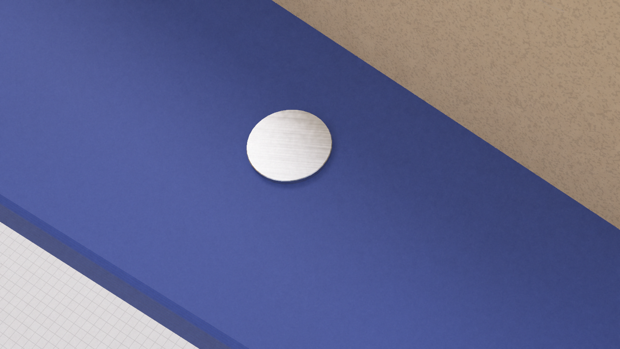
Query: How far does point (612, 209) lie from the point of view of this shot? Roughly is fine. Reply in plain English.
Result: It's roughly 0.22 meters from the lens.
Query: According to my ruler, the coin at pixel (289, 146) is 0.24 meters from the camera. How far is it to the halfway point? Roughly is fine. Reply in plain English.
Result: That comes to 0.12 meters.
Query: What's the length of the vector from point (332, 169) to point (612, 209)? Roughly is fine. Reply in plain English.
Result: I get 0.08 meters.
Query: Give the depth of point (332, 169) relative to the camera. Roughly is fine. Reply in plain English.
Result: That's 0.24 meters.
